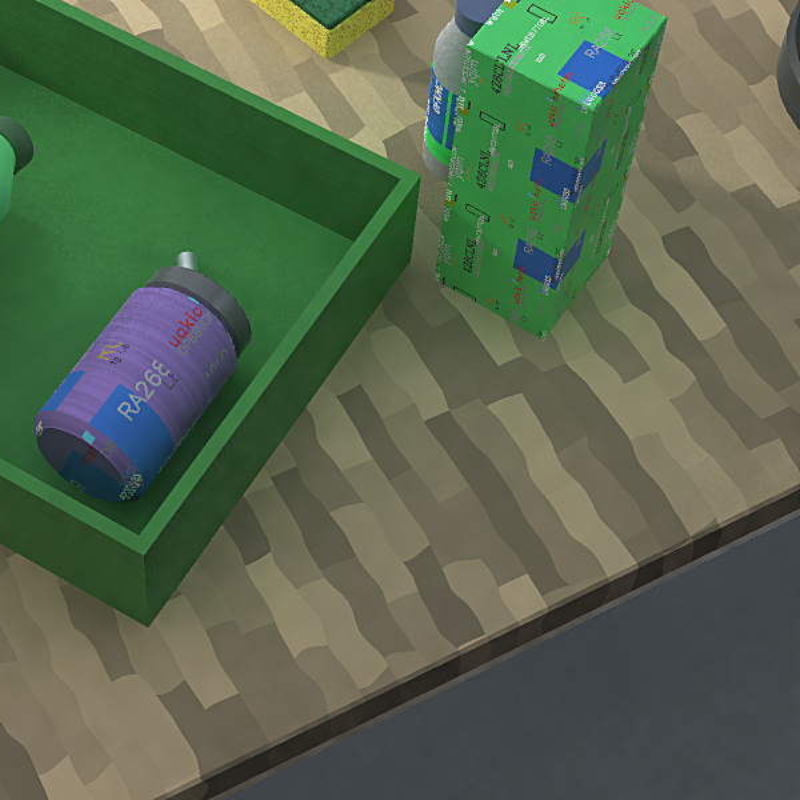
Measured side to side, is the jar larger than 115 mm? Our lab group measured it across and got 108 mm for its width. no
